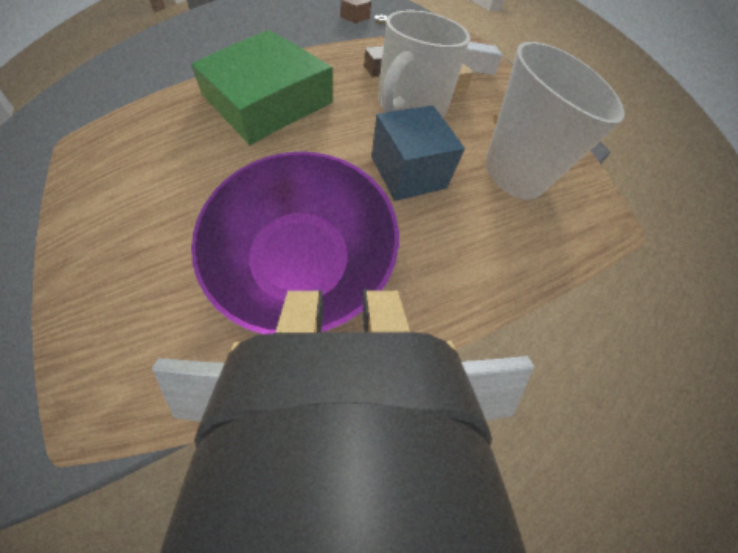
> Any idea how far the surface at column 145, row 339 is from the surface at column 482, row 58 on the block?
44.3 cm.
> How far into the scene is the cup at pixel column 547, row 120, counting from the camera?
18.7 cm.
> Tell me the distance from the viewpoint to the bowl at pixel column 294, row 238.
23.4 cm.
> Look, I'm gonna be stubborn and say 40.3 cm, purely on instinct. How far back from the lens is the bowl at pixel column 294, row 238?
23.4 cm.
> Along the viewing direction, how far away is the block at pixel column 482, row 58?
32.6 cm.
